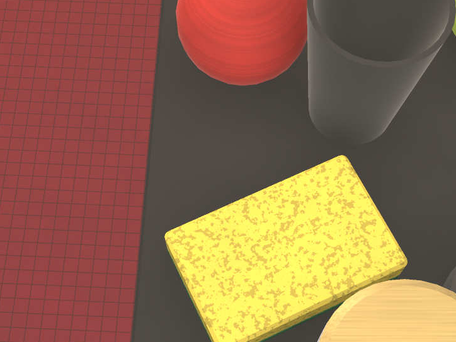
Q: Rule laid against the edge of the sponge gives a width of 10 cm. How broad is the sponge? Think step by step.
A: Actual span = 10.0 cm, as given
No estimate is needed, so the answer is 10.0 cm.
